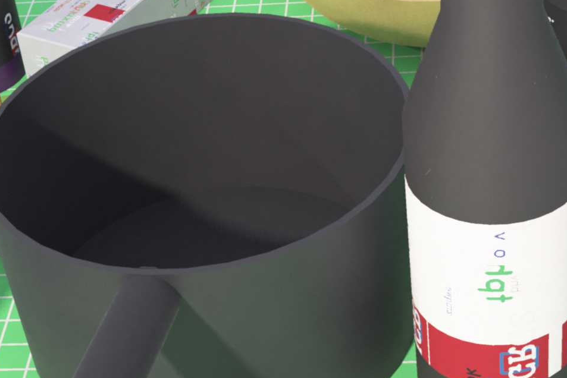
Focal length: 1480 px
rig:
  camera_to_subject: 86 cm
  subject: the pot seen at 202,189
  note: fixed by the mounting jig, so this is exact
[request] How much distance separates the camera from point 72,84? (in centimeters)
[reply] 78.4 cm
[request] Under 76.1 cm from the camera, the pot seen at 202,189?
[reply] no
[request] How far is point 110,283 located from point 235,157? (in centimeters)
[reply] 22.1 cm
